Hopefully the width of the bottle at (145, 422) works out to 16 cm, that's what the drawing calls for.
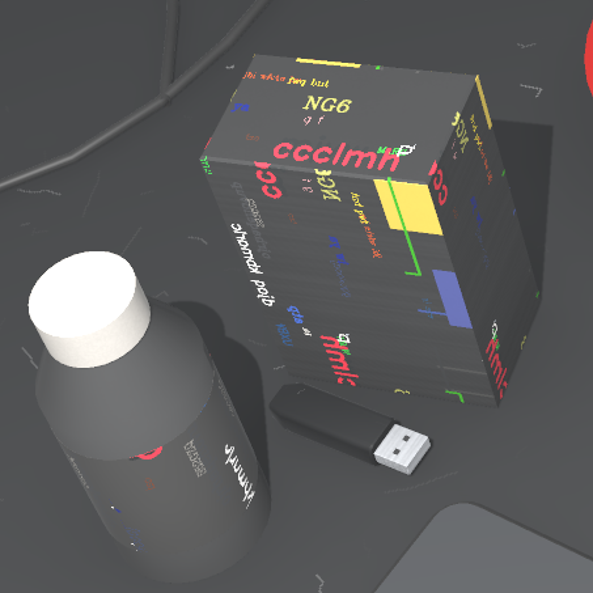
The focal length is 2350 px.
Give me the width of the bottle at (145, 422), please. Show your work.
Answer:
Distance from the camera ≈ 65.1 cm
Endpoints: (66, 453), (219, 377)
Size in the image = √((219 - 66)² + (453 - 377)²) = 171 px
Real size = distance from the camera · size in the image / focal length = 65.1 · 171 / 2350 = 4.7 cm
